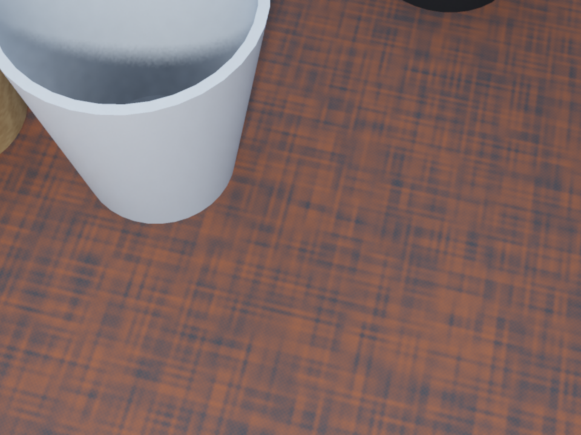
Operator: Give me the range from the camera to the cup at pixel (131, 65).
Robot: 27cm.
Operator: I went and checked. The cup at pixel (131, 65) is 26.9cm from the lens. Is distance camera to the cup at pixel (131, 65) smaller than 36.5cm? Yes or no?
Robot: Yes.
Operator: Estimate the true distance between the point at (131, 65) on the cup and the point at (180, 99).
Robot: 8.7cm.
